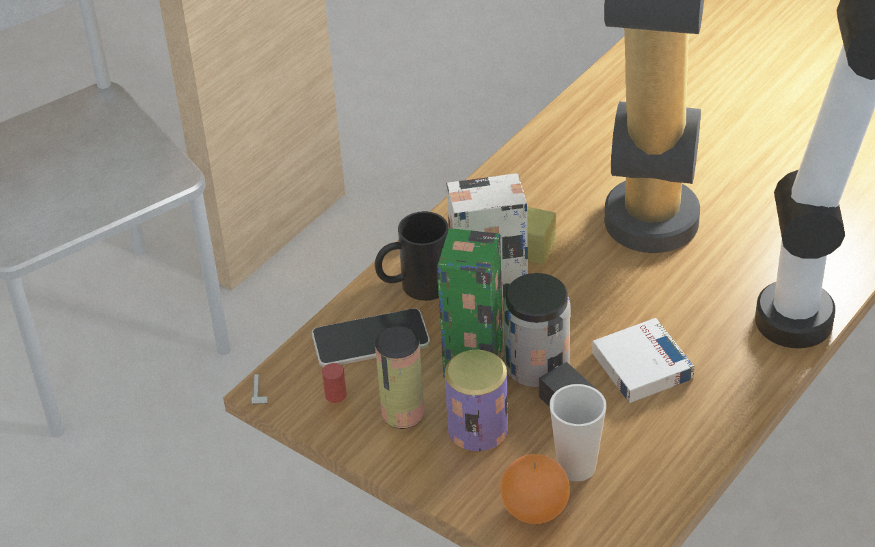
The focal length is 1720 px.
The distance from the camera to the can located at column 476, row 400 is 2.03 m.
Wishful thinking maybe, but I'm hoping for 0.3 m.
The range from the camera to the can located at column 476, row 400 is 2.03 m.
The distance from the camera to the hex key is 2.18 m.
